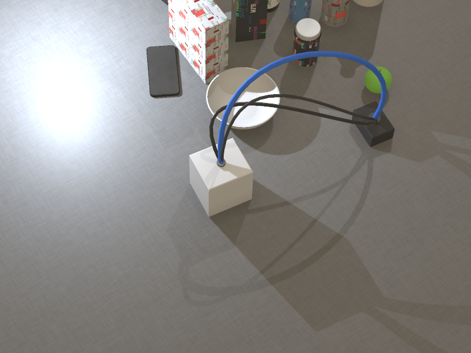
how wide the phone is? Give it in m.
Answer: approximately 0.07m
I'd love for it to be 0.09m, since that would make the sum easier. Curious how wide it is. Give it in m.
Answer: approximately 0.07m
